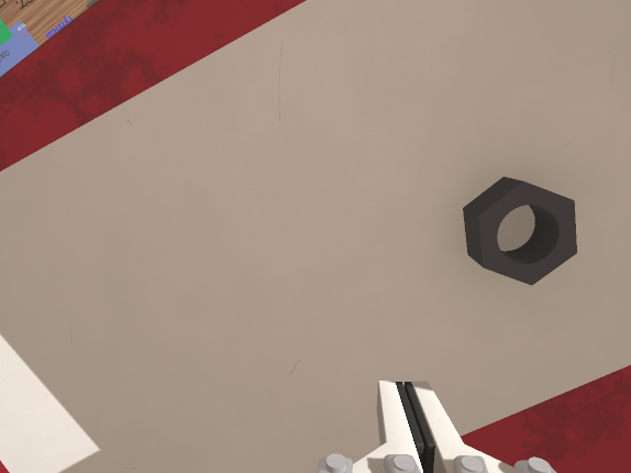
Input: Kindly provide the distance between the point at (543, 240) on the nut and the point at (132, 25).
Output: 0.198 m
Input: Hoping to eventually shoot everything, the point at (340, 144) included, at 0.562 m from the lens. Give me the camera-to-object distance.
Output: 0.187 m
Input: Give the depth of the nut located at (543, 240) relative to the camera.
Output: 0.184 m
